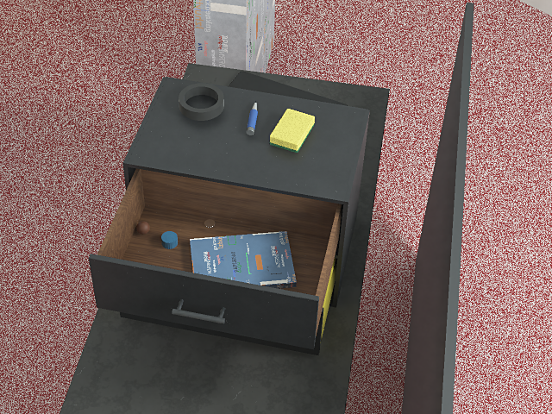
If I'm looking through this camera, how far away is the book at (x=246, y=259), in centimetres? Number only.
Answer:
213
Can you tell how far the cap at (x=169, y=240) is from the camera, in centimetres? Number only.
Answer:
216
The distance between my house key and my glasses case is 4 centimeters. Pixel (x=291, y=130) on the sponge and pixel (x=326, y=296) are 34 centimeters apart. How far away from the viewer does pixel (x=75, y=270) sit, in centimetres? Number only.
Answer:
308
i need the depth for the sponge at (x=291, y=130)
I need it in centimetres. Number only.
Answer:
202
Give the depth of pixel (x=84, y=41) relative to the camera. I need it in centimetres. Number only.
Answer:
387
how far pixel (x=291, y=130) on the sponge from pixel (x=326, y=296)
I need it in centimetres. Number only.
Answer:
34
